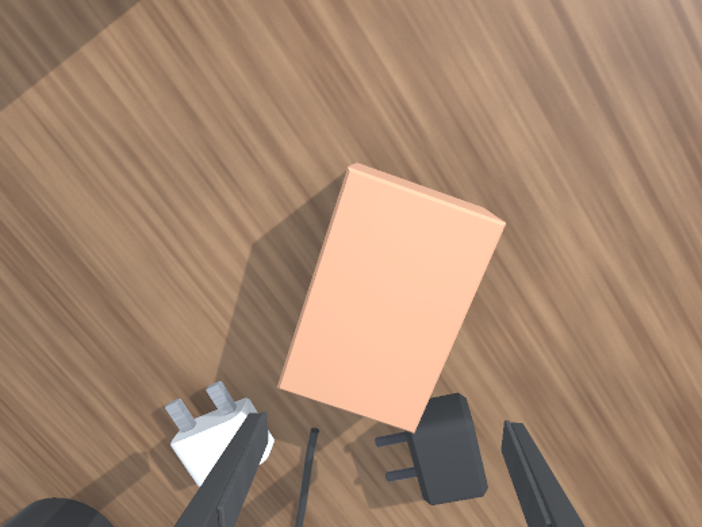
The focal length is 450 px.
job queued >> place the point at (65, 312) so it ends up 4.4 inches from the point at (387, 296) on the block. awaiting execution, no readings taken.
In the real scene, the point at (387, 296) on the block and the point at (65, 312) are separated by 6.1 inches, point to point.
